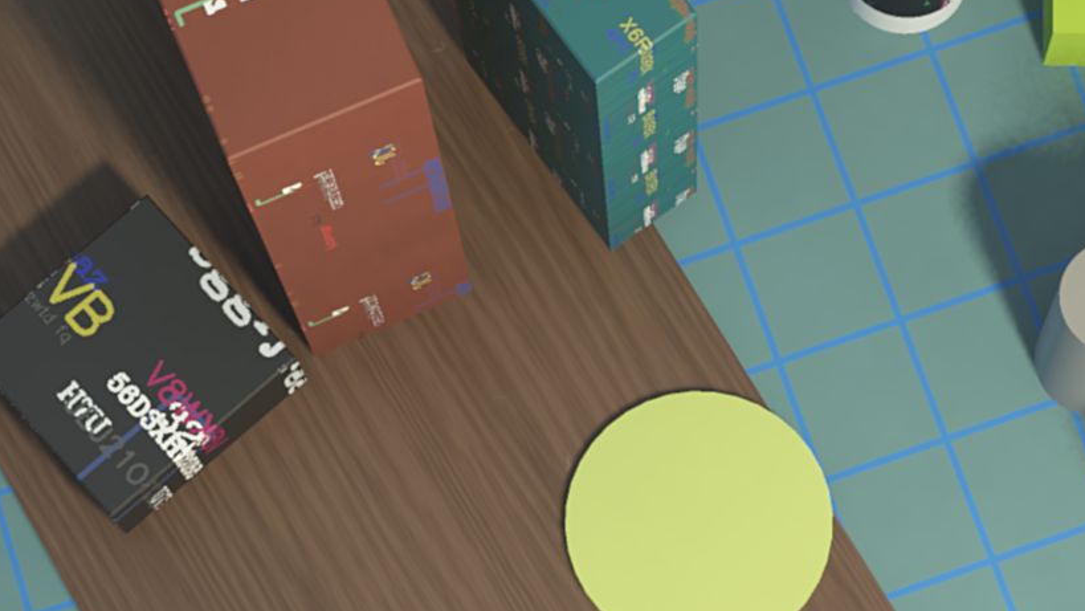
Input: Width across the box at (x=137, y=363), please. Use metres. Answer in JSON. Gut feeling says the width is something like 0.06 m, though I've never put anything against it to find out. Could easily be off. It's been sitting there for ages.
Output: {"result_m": 0.08}
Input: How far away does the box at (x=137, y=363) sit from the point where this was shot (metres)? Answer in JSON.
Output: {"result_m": 1.03}
